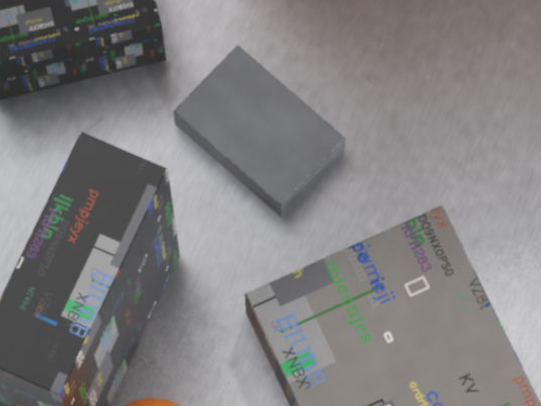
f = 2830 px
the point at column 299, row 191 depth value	2 metres
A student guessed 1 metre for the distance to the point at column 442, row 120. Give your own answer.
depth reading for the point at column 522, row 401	1.9 metres
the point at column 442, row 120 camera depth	2 metres
